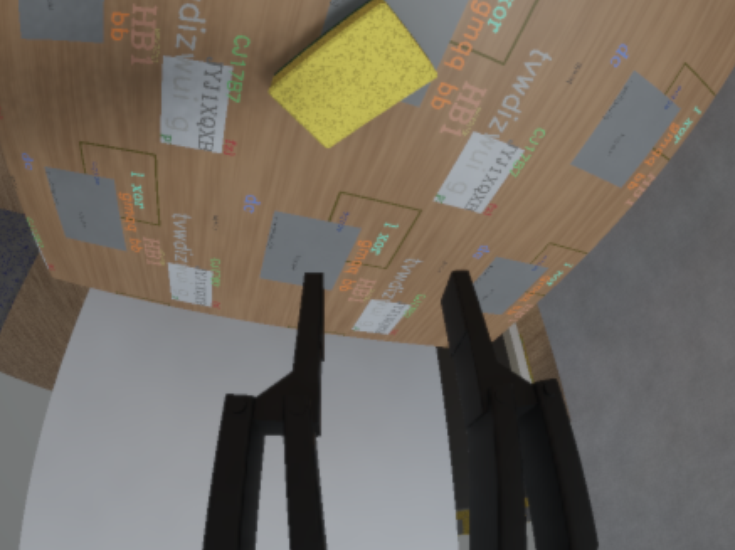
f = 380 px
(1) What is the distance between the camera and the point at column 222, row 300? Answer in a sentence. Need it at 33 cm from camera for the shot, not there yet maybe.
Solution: It's about 44 cm away.
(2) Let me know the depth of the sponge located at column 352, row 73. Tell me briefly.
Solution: About 20.4 cm.
